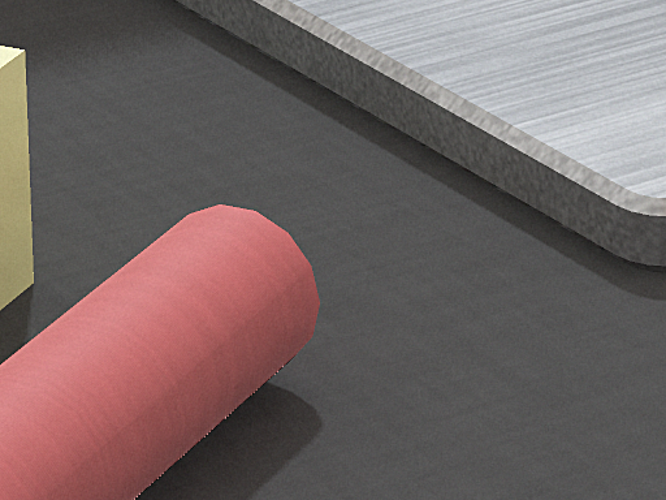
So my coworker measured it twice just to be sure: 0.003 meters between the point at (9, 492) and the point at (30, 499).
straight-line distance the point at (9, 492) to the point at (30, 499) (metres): 0.003
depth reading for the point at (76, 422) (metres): 0.499
